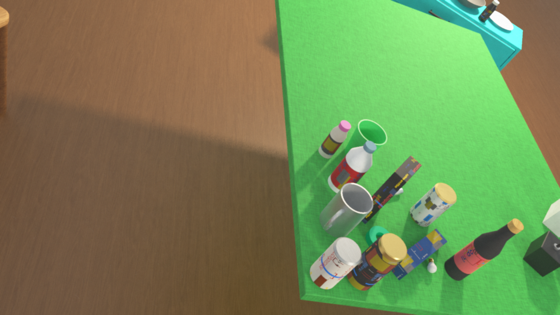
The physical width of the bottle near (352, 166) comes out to 0.2ft.
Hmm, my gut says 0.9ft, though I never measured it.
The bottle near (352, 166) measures 0.2ft across.
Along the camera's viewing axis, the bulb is 4.1ft out.
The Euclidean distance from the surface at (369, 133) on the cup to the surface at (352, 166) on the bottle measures 0.7ft.
